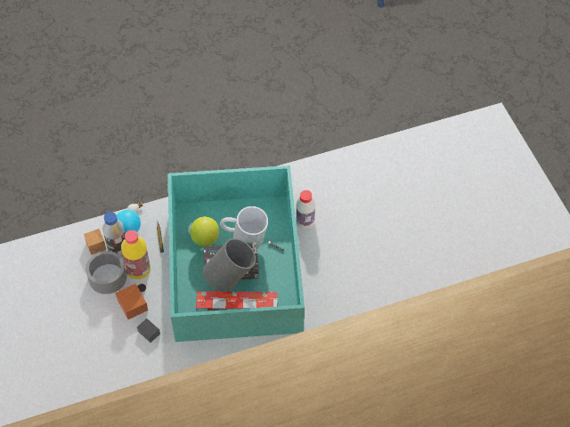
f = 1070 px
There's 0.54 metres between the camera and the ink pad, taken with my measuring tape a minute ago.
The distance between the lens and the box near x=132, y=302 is 2.5 metres.
